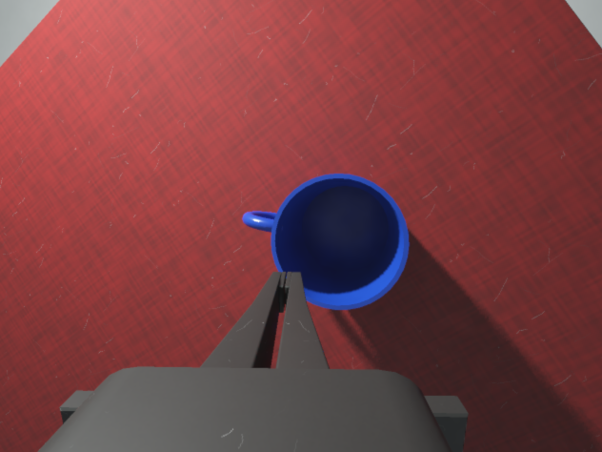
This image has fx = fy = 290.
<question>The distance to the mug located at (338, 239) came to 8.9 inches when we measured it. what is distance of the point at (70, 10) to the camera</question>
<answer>10.2 inches from the camera.</answer>
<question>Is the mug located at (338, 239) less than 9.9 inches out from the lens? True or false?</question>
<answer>true</answer>
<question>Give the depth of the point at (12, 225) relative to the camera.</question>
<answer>The camera is 11.5 inches from the point at (12, 225).</answer>
